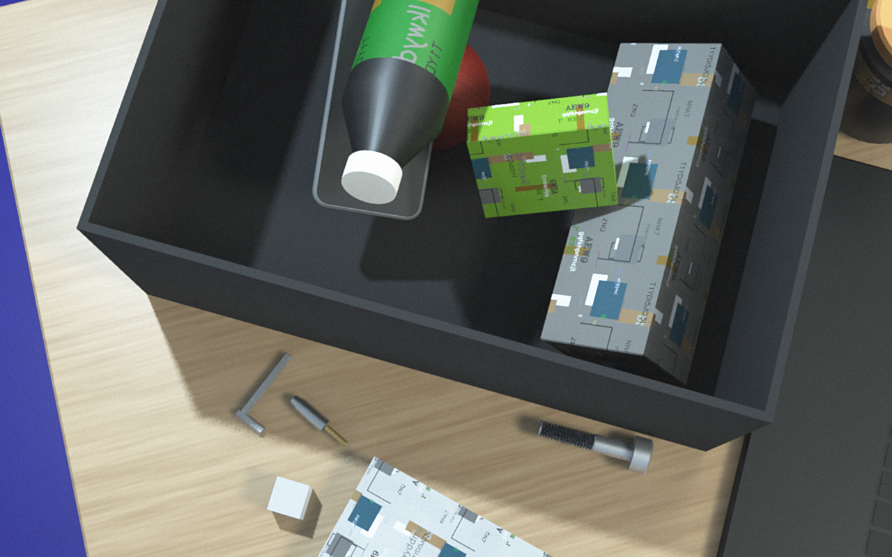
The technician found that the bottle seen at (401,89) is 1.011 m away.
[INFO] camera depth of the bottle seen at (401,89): 1.011 m
